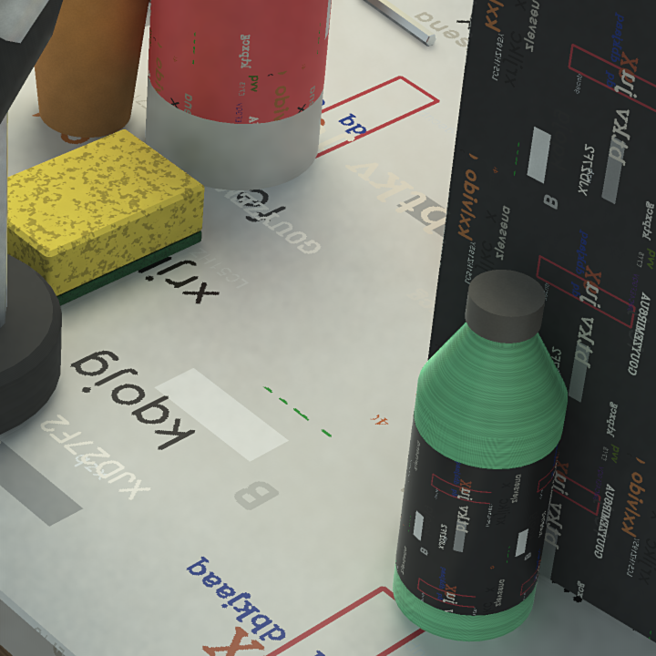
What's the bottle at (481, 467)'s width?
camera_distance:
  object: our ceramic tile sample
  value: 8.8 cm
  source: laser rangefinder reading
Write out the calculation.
Distance: about 108.0 cm
Endpoints: (410, 443), (556, 467)
Size in the image = sqrt((556 - 410)^2 + (467 - 443)^2) = 148 px
Focal length: about 2710 px
Physical size = distance * size in the image / focal length = 108.0 * 148 / 2710 = 5.9 cm
